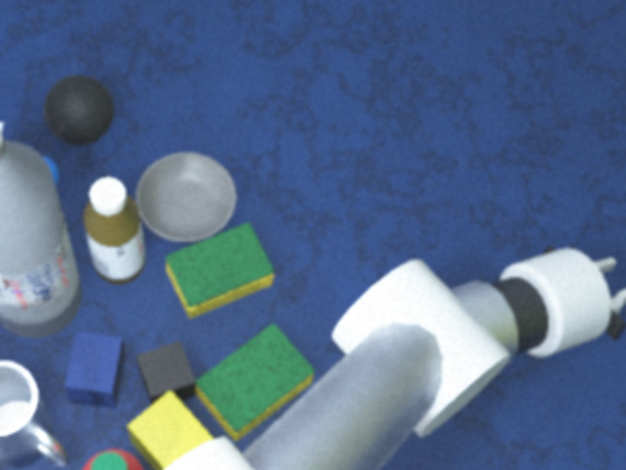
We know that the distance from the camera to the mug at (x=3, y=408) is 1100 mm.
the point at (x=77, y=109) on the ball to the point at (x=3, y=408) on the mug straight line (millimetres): 299
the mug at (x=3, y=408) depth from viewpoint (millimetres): 1100
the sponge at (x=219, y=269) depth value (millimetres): 1145
